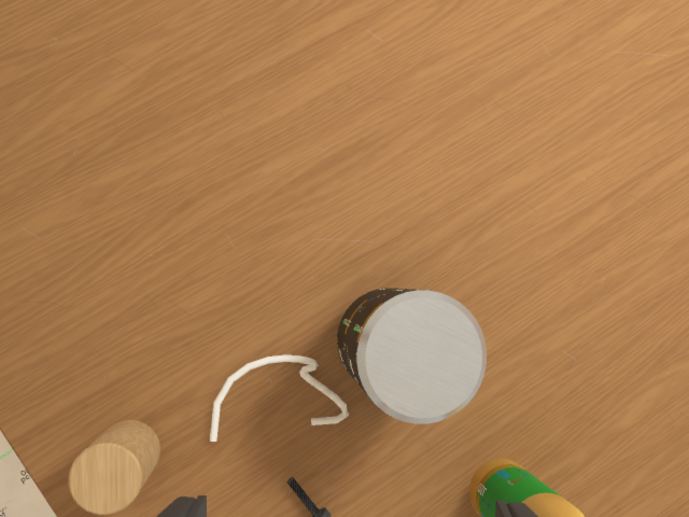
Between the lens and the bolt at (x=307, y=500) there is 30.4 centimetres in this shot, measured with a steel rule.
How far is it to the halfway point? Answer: 15.2 centimetres
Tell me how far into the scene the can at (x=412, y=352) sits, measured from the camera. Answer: 24 centimetres
